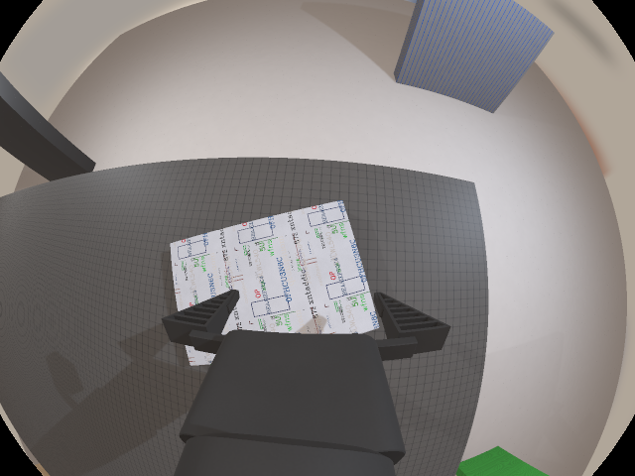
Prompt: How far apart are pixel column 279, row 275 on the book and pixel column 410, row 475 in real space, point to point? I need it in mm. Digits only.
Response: 307

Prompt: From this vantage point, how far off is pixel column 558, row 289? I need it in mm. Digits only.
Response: 867

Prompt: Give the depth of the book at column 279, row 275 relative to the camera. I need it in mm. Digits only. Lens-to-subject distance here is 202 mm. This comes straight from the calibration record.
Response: 202

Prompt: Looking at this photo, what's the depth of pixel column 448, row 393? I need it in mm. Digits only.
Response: 184

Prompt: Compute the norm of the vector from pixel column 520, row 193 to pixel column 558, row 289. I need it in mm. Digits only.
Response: 716

